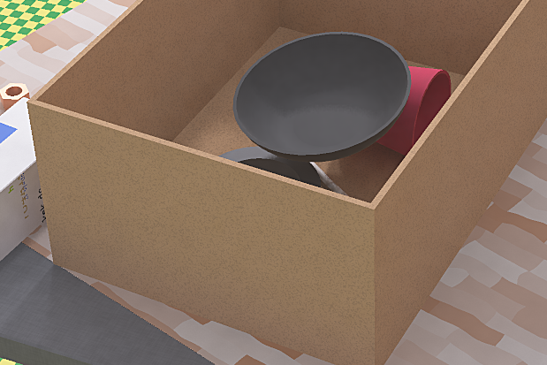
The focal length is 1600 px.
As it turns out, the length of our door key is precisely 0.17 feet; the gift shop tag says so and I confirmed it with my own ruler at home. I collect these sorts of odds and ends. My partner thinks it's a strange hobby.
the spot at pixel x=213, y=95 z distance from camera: 5 feet
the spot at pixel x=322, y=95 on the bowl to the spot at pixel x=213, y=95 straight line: 0.5 feet
